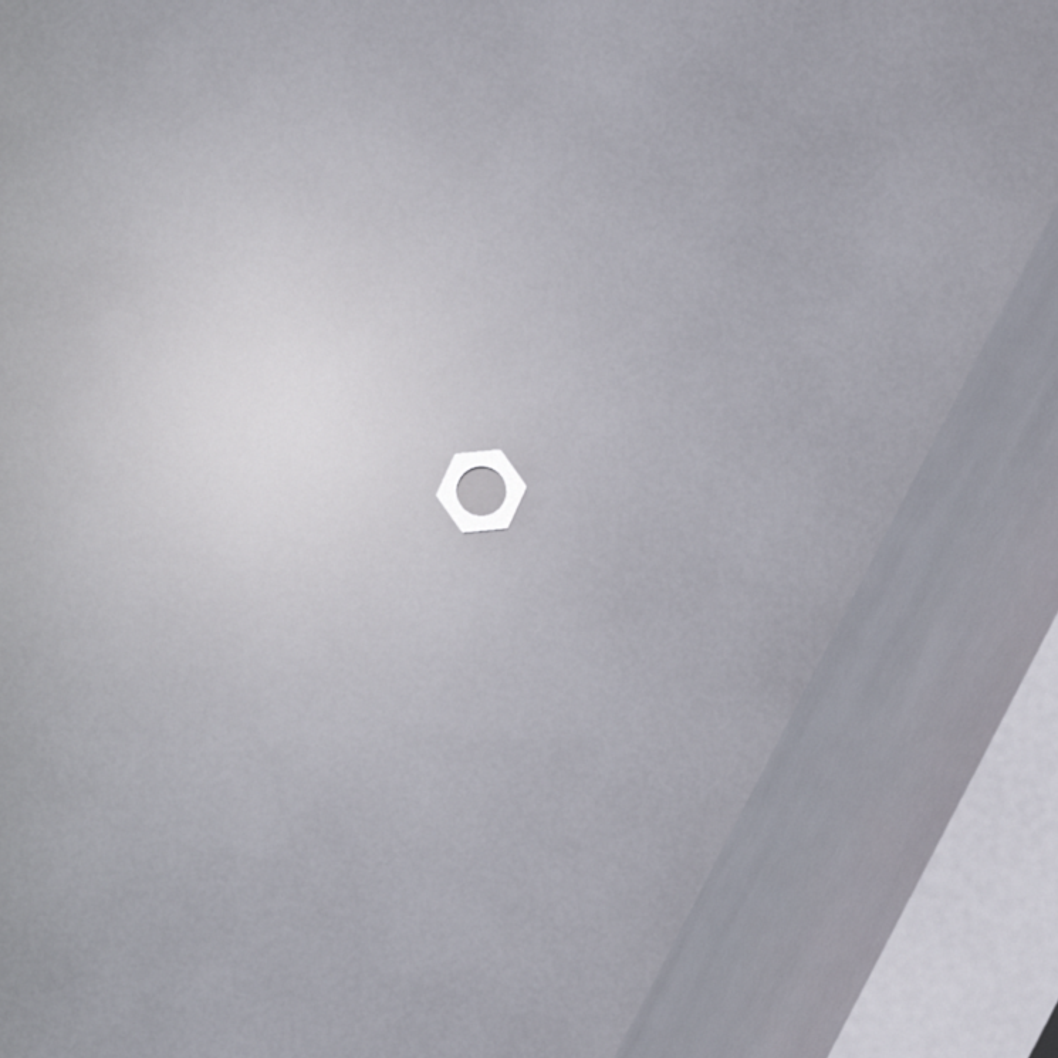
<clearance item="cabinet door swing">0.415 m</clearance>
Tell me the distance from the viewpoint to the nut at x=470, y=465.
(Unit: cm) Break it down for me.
Physical size ≈ 1.1 cm
Opposite edges: (438, 496), (524, 488)
Size in pixels = √((524 - 438)² + (496 - 488)²) = 86 px
Focal length ≈ 2950 px
Depth = focal length × physical size / size in pixels = 2950 × 1.1 / 86 = 37.7 cm
